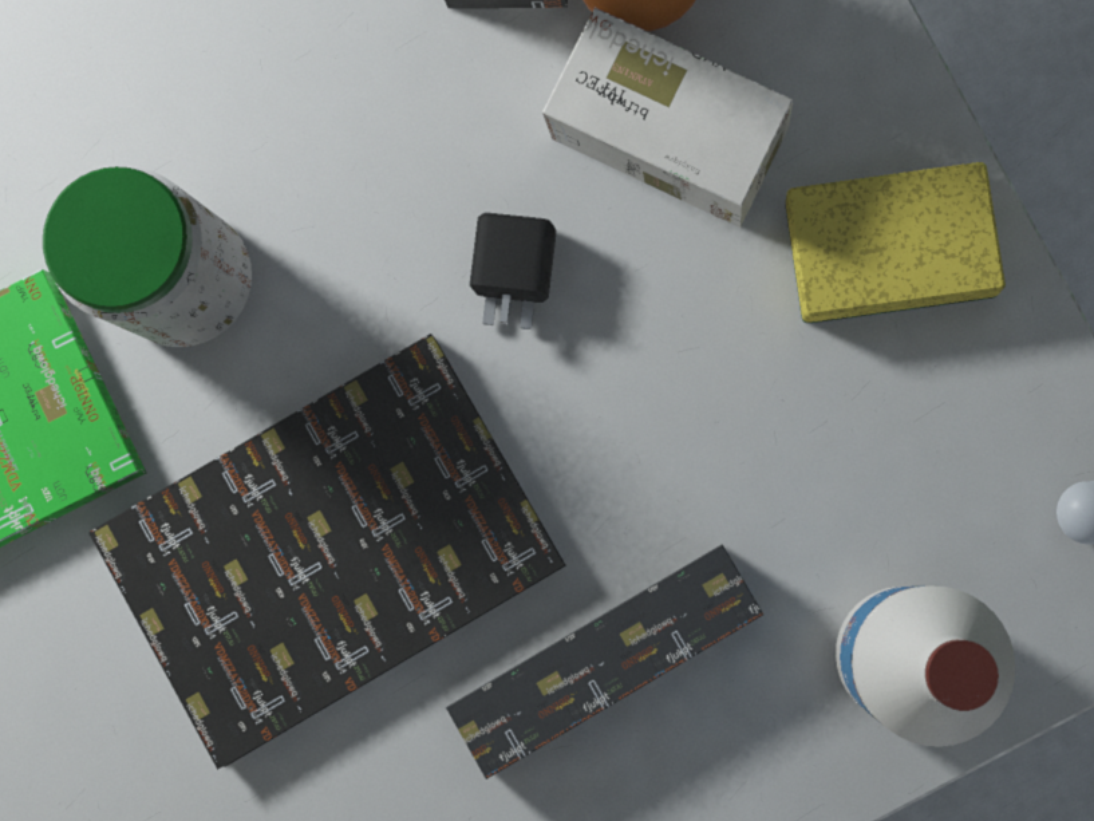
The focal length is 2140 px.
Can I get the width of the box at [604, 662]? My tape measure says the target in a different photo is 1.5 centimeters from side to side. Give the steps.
Depth ≈ 117.7 cm
Endpoints: (583, 626), (625, 697)
Size in the image = √((625 - 583)² + (697 - 626)²) = 82 px
Real size = depth · size in the image / focal length = 117.7 · 82 / 2140 = 4.5 cm
